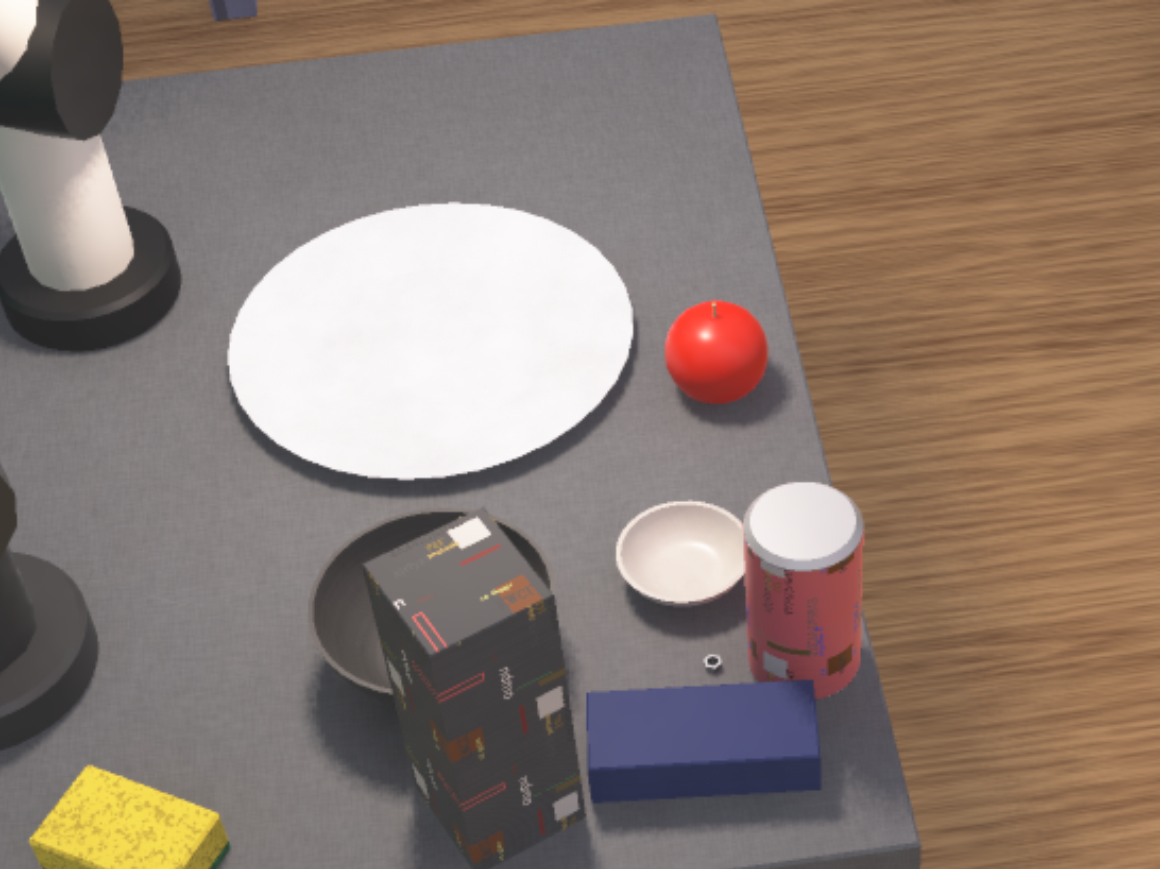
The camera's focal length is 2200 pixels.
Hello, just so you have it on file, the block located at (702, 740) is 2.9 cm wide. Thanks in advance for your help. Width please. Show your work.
True size = 2.9 cm (your figure)
No estimate is needed, so the answer is 2.9 cm.
